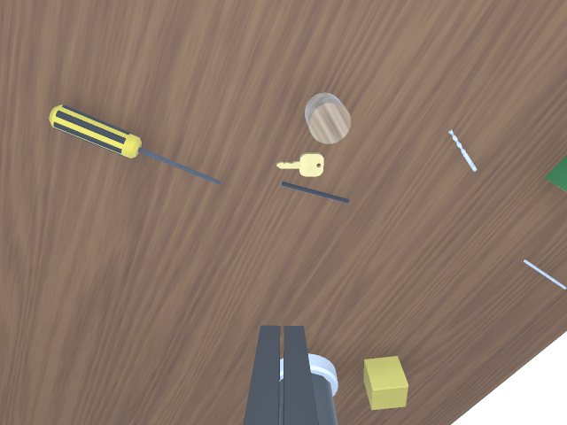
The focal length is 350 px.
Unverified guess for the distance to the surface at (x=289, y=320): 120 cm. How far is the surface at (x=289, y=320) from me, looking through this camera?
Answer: 40.7 cm
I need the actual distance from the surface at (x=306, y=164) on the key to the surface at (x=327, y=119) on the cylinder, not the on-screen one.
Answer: 5.8 cm
